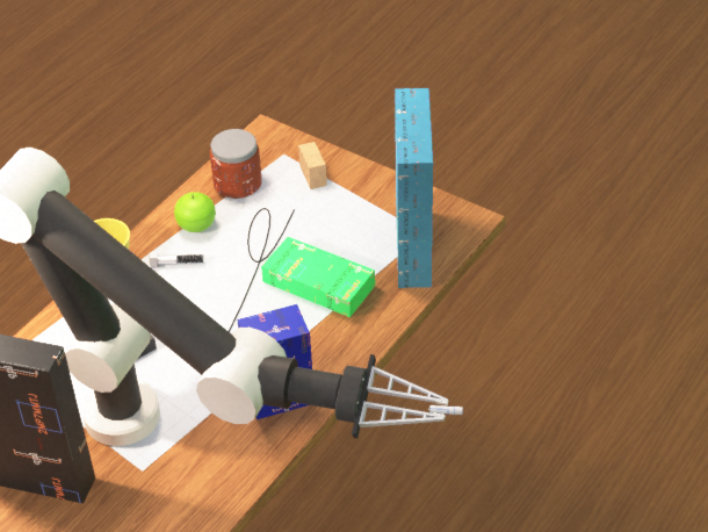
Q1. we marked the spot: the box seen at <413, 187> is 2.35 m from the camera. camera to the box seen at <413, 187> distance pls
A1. 2.35 m

